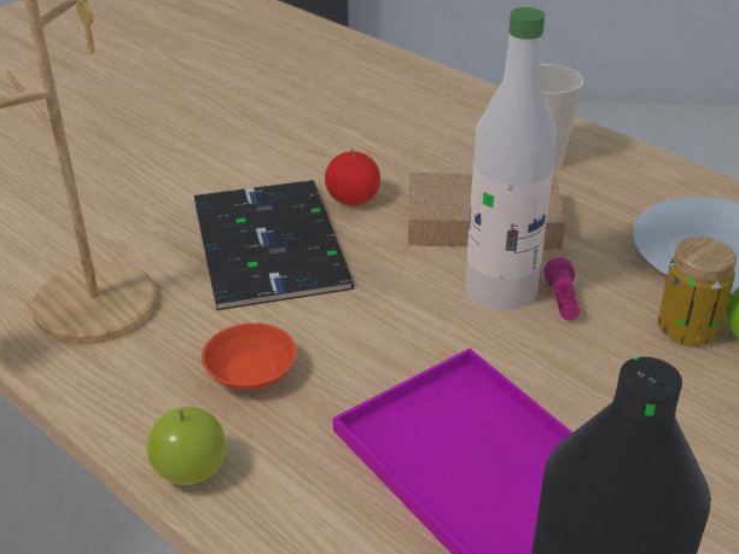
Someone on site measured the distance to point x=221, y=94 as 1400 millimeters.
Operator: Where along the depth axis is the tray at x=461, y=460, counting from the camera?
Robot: 851 millimeters
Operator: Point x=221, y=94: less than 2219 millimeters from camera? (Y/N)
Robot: Y
